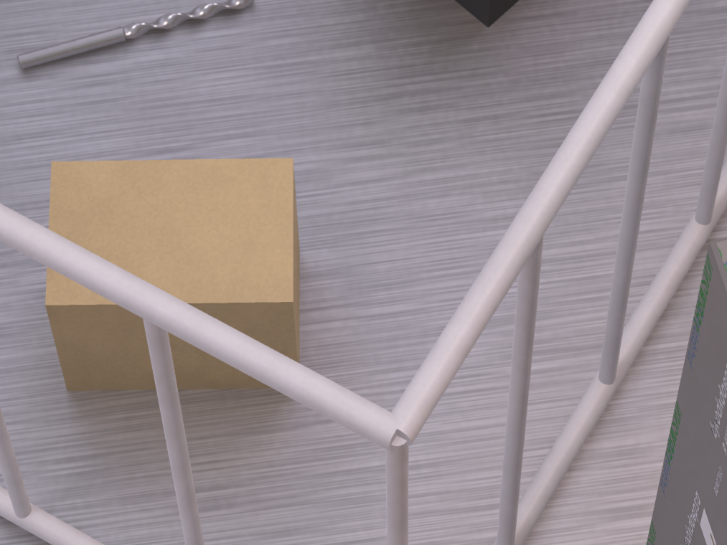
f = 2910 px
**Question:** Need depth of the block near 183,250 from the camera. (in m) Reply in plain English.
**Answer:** 0.61 meters, roughly.

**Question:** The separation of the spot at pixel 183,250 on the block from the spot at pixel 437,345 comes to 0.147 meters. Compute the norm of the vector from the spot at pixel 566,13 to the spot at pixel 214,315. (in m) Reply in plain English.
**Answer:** 0.129 meters

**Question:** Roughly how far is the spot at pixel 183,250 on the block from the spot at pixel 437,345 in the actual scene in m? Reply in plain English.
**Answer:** Straight line: 0.147 meters.

